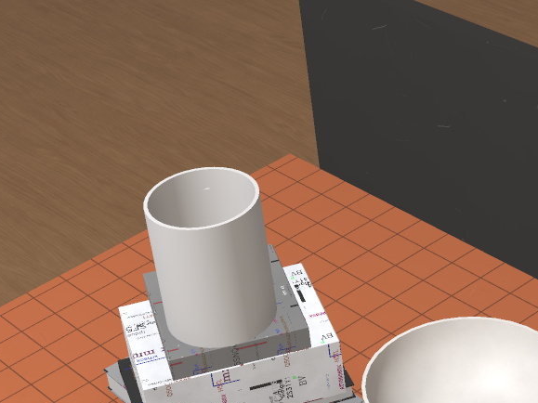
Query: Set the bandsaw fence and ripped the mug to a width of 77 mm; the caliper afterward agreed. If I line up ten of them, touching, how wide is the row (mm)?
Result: 770 mm
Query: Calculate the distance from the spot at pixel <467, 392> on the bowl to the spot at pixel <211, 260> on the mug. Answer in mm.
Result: roughly 239 mm
